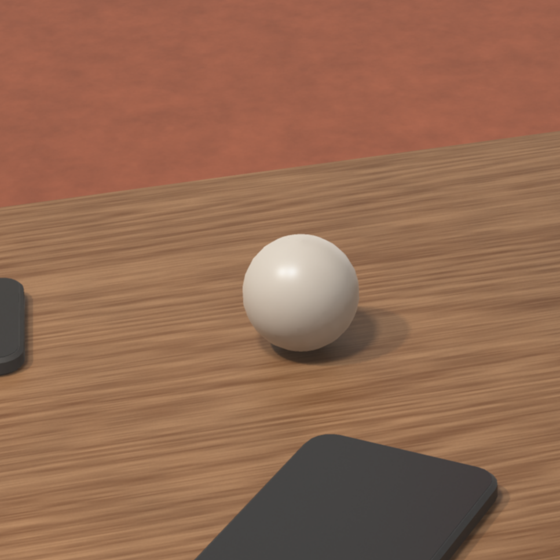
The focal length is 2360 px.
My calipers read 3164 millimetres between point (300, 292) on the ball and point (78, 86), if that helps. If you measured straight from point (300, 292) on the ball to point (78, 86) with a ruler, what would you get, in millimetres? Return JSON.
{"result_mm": 3164}

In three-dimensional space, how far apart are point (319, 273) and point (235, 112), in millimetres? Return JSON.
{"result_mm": 3001}

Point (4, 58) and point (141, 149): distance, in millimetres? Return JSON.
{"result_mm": 509}

